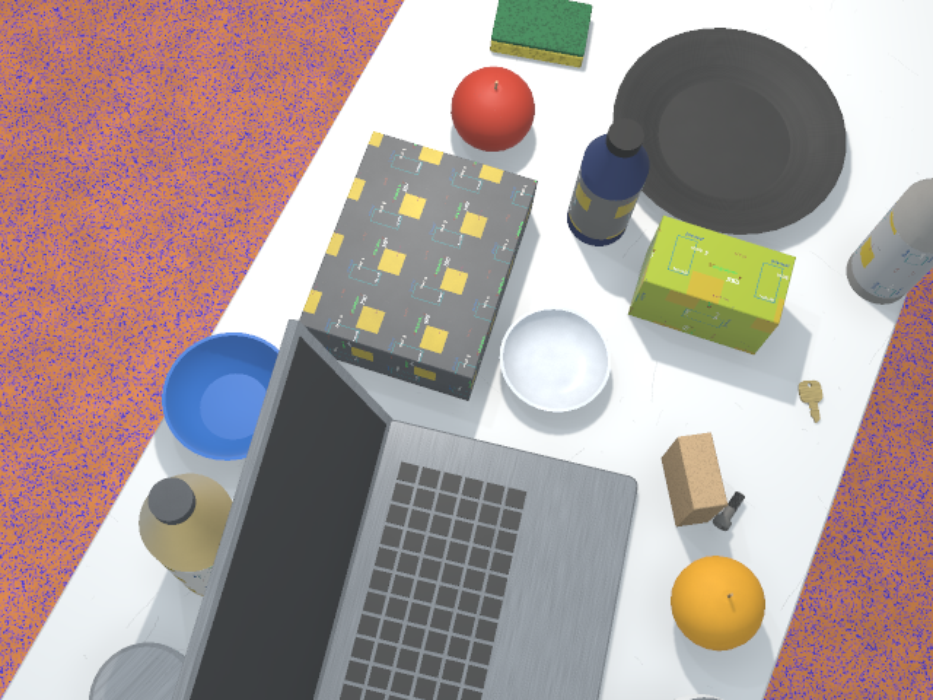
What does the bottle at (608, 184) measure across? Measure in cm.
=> approximately 5.5 centimetres
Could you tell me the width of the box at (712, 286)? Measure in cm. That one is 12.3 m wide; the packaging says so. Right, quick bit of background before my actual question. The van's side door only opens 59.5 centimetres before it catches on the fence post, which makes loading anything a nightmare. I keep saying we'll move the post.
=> About 12.3 centimetres, going by the photo. Is 12.3 m a typo?
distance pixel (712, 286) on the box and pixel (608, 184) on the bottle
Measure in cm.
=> approximately 12.5 centimetres
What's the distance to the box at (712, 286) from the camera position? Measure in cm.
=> approximately 103.2 centimetres
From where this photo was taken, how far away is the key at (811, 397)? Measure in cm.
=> approximately 108.4 centimetres
